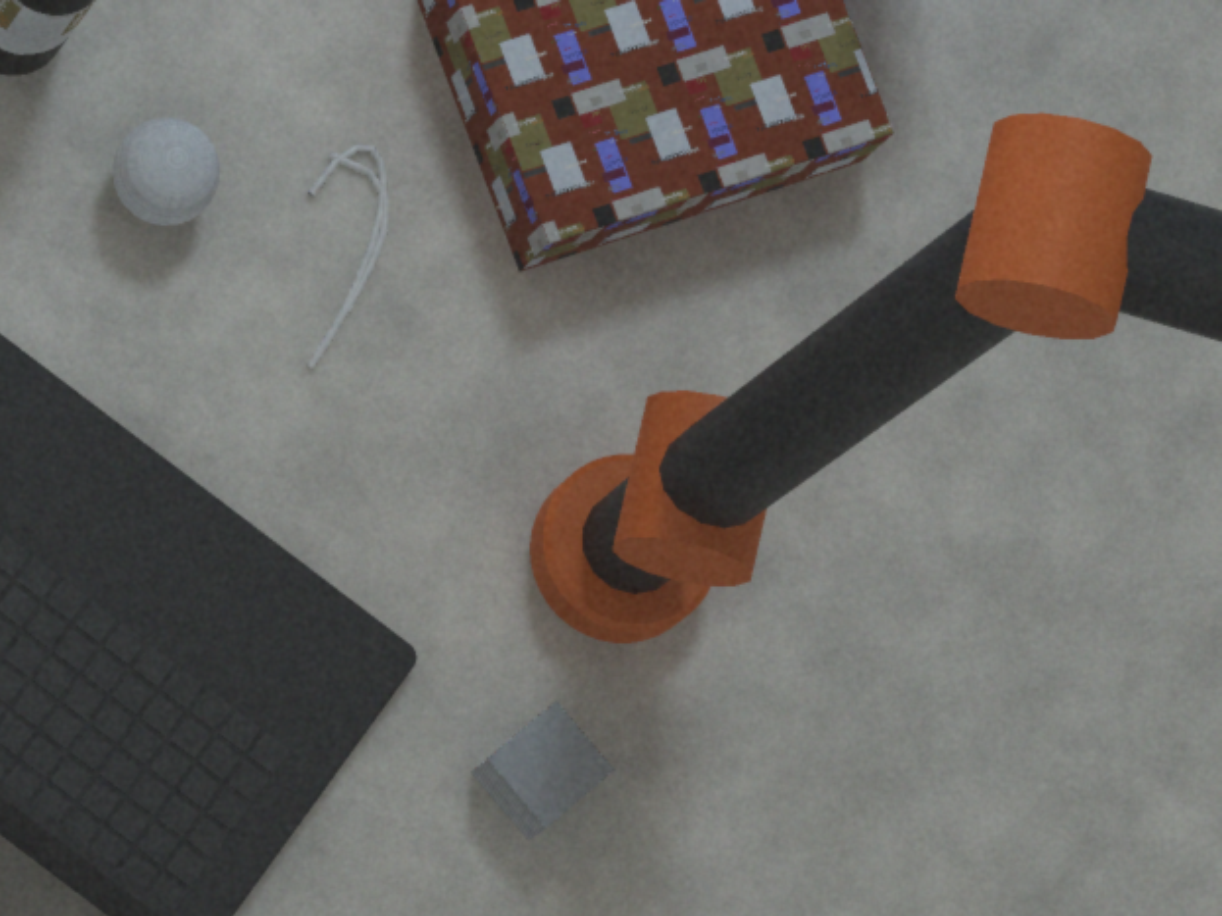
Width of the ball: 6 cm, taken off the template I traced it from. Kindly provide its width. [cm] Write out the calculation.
Physical span = 6.0 cm (given)
So the width is 6.0 cm.
